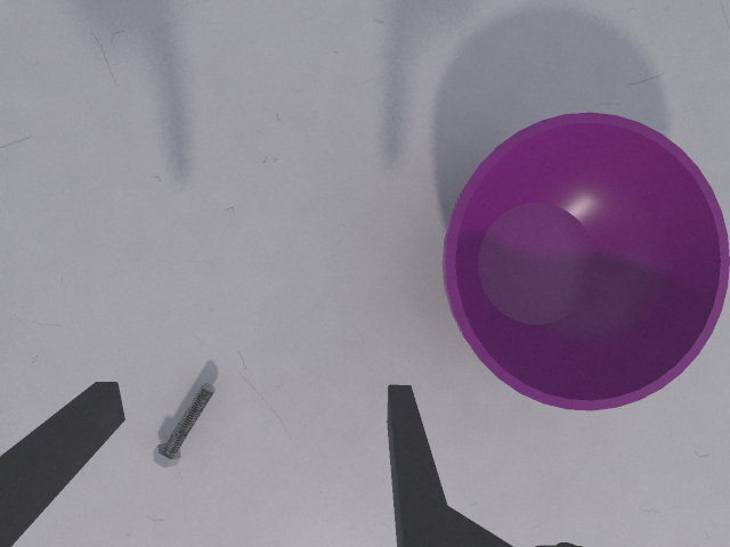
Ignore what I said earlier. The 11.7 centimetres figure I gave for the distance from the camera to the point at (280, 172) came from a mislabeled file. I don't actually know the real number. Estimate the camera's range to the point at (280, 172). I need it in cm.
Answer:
14.1 cm.
